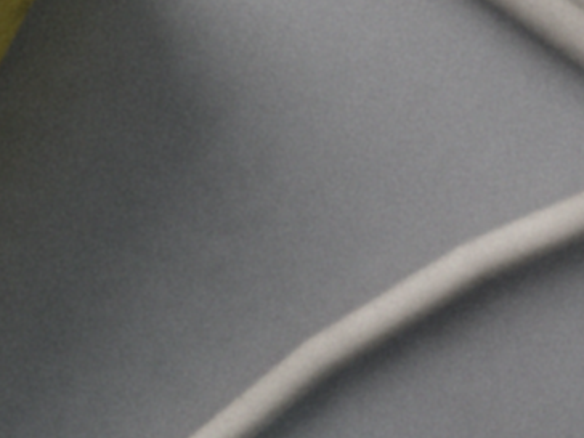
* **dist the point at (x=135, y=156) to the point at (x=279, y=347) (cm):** 3.3
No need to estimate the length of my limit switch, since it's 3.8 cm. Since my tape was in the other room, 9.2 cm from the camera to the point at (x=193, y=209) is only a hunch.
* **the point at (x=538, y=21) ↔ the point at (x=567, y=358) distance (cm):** 4.8
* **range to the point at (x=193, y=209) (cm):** 9.8
